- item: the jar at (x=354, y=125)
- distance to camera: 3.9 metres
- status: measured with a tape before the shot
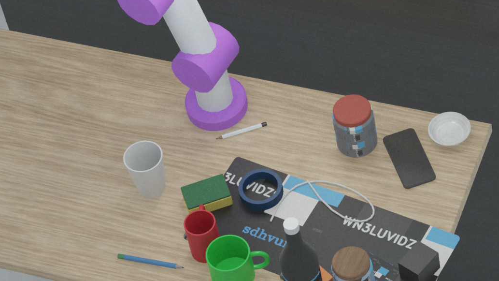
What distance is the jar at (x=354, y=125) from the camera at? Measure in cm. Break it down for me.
Depth ≈ 390.0 cm (as stated)
Answer: 390.0 cm
